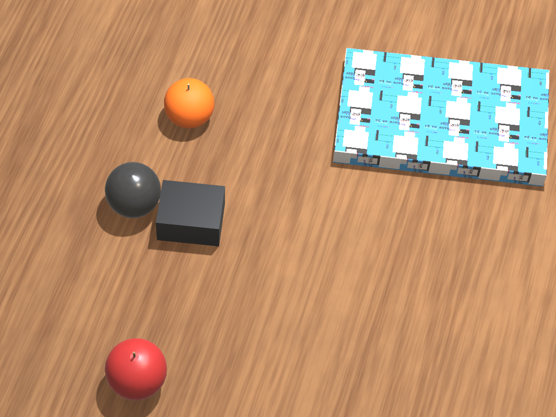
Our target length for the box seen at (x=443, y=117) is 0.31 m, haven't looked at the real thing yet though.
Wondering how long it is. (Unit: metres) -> 0.26 m.
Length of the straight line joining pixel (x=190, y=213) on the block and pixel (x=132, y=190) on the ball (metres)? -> 0.07 m.
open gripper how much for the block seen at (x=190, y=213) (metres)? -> 0.08 m.
